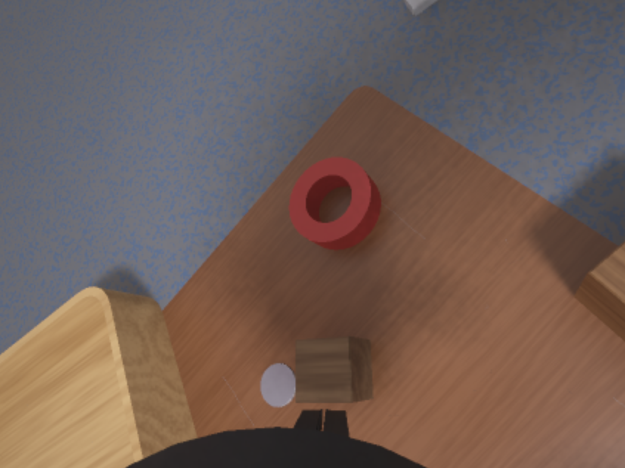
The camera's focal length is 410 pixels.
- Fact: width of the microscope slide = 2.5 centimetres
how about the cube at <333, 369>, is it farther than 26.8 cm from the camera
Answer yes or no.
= No.
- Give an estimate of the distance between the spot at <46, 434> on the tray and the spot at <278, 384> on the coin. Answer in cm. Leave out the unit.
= 21.7
